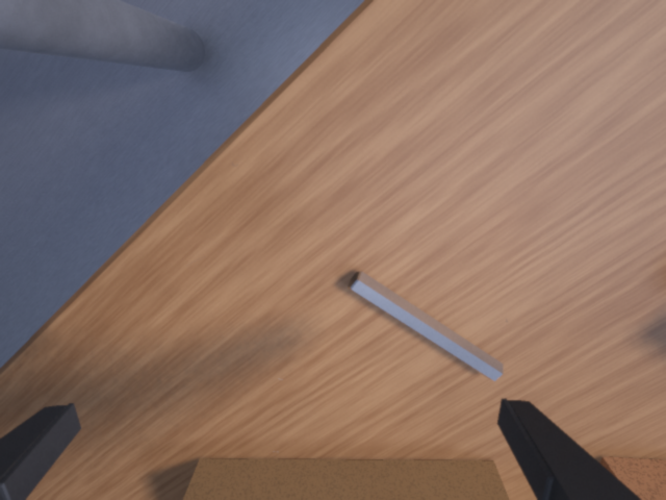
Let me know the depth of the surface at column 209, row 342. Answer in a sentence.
The surface at column 209, row 342 sits 5.9 in from the camera.
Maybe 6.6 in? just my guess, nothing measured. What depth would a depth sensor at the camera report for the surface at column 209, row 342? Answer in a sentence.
The z-distance from the camera to the surface at column 209, row 342 is 5.9 in.
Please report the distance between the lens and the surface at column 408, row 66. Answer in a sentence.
The surface at column 408, row 66 sits 4.4 in from the camera.
